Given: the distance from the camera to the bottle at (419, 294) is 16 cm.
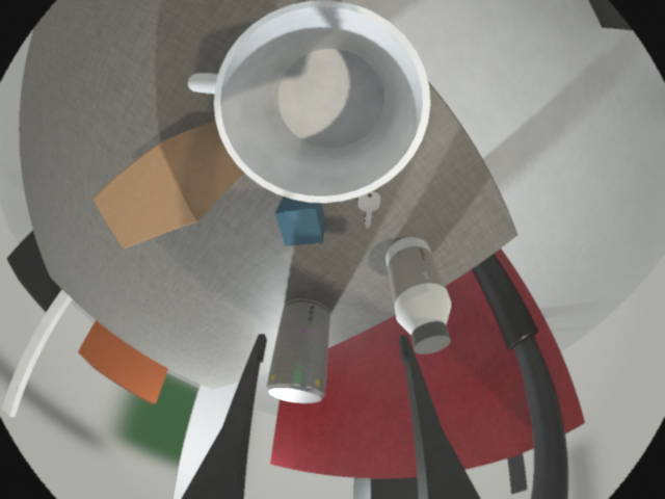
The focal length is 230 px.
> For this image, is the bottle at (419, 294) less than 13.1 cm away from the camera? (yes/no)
No.
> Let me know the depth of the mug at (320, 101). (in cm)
That's 13.9 cm.
